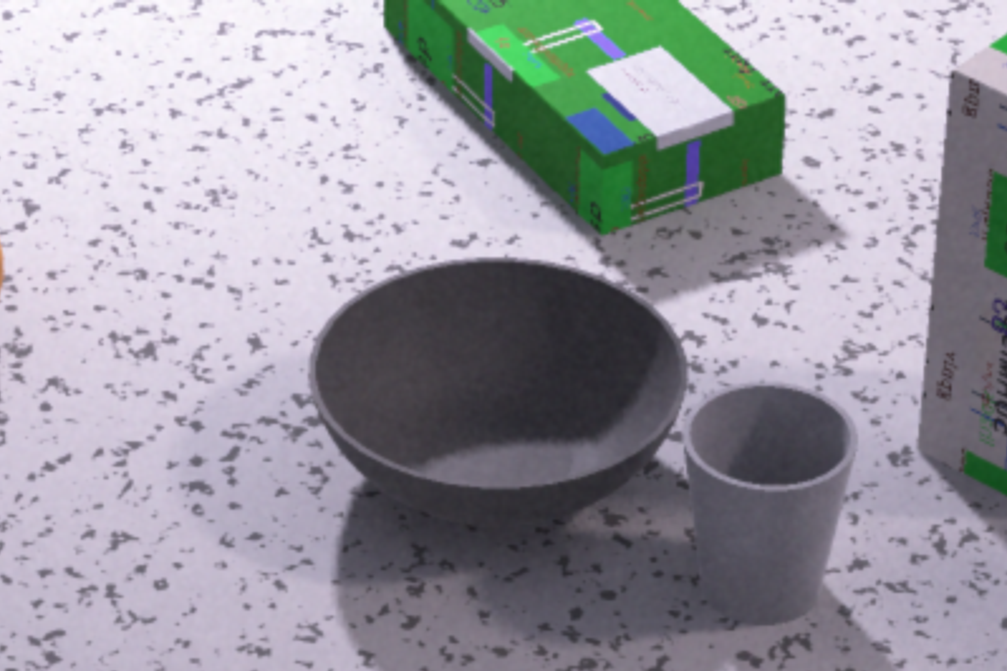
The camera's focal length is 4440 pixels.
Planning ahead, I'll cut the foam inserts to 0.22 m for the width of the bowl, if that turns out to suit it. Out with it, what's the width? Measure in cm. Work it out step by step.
Distance ~ 189.1 cm
Edge pixels: (314, 392), (685, 392)
Size in pixels = 685 - 314 = 371 px
Physical size = distance * size in pixels / focal length = 189.1 * 371 / 4440 = 15.8 cm
